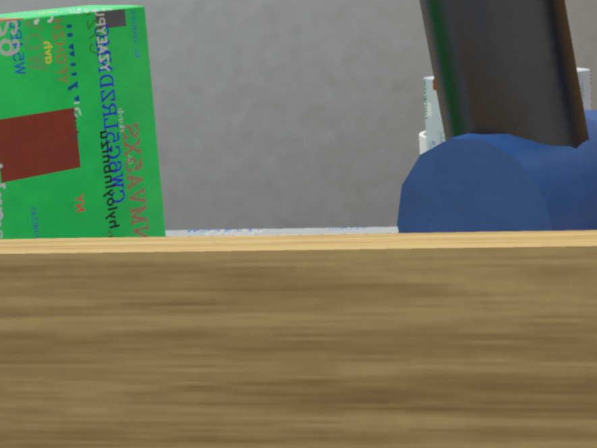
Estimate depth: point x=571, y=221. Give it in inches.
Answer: 27.8 inches or so.
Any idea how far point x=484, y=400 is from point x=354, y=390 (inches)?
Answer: It comes to 1.6 inches.
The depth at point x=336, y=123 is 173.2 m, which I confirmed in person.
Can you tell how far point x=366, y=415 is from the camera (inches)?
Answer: 16.2 inches, roughly.
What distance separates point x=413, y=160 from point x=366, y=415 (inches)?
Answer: Looks like 165.1 inches.
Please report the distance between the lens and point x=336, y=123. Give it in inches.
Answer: About 173.2 inches, going by the photo. Is 173.2 m a typo?
